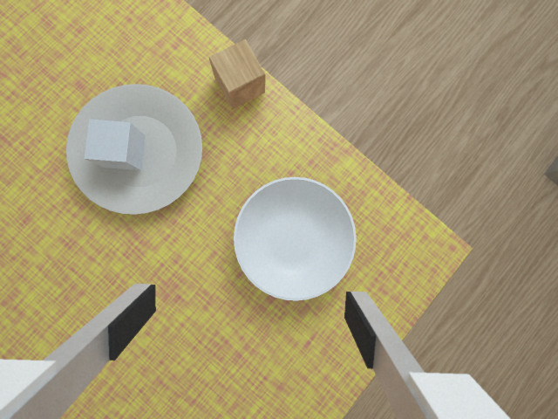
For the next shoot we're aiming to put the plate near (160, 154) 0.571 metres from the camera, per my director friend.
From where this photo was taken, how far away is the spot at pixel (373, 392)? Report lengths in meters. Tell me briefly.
Around 1.031 metres.

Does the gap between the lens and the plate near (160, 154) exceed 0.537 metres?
No

